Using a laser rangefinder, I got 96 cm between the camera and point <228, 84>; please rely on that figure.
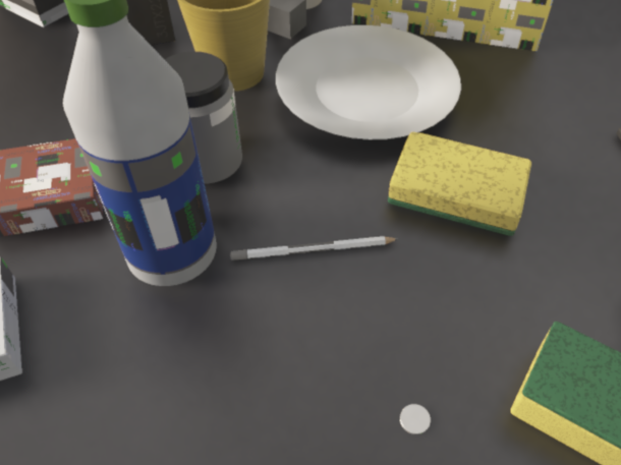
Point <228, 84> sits 96 cm from the camera.
